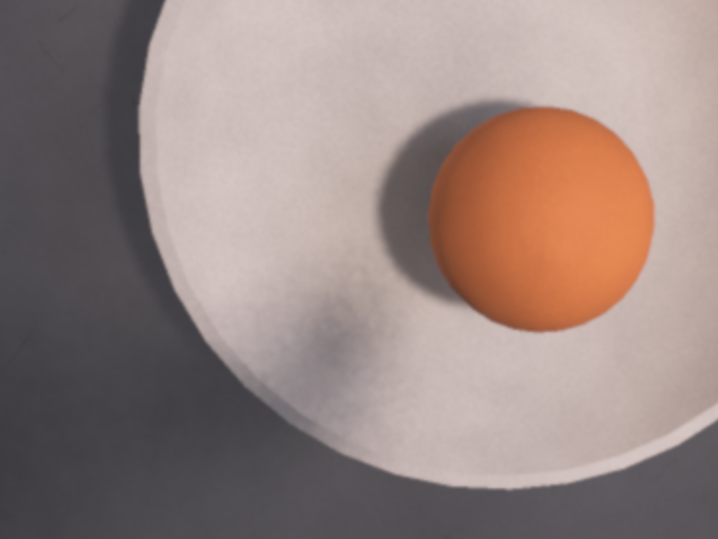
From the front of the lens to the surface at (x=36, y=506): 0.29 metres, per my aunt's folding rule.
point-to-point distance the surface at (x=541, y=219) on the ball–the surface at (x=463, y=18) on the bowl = 0.053 metres
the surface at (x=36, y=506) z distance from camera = 0.29 metres
